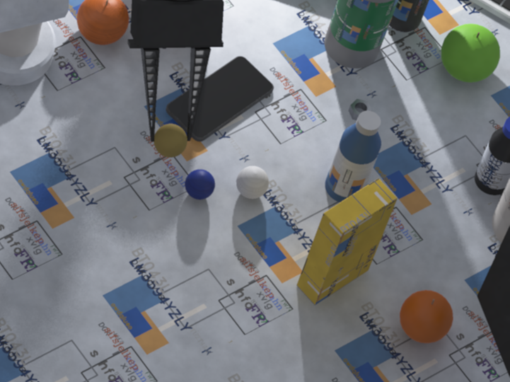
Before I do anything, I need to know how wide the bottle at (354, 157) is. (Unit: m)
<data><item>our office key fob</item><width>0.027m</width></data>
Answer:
0.05
